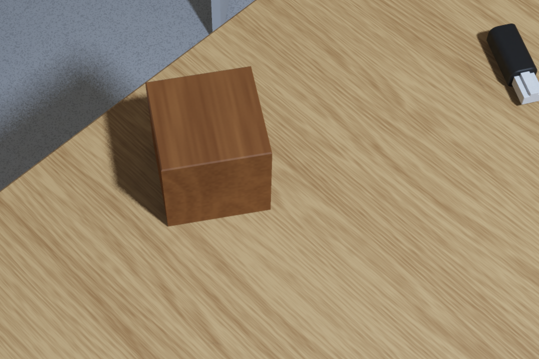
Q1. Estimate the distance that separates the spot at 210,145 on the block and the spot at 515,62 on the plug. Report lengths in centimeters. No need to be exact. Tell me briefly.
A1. Around 19 cm.

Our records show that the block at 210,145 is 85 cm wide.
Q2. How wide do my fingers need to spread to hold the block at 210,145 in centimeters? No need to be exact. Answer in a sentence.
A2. About 6 cm, going by the photo. Is 85 cm a typo?

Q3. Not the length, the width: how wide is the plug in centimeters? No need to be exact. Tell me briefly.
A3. Roughly 2 cm.

